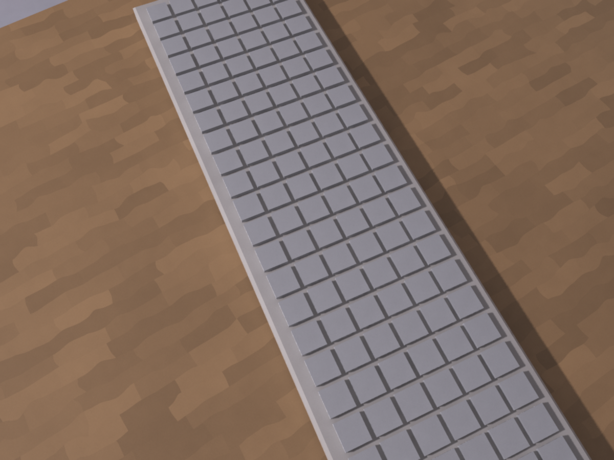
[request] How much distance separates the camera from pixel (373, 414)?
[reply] Around 29.8 centimetres
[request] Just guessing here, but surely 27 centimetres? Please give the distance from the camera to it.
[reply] Around 29.8 centimetres
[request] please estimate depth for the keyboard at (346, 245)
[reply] Around 34.1 centimetres
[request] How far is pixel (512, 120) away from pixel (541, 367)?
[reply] Around 18.3 centimetres
